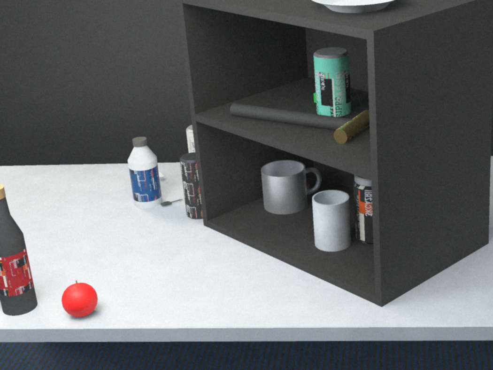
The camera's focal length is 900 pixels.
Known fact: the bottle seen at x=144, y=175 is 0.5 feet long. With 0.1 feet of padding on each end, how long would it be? 0.7 feet
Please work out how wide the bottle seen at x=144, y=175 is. 0.2 feet
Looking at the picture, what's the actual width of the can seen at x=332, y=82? 0.2 feet
